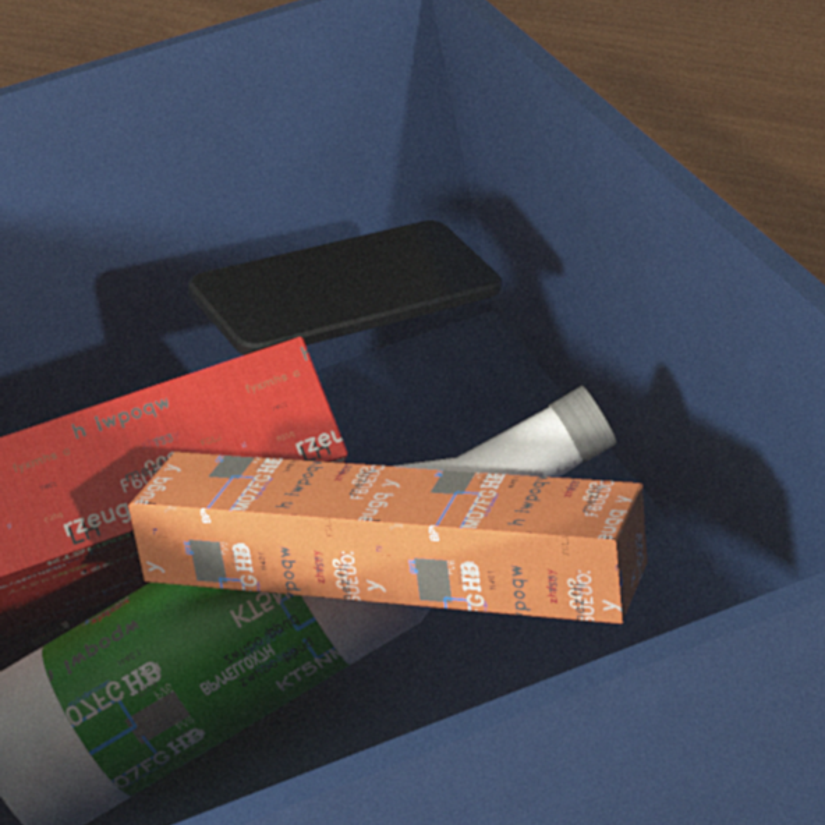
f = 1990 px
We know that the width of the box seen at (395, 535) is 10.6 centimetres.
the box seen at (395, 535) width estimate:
10.6 centimetres
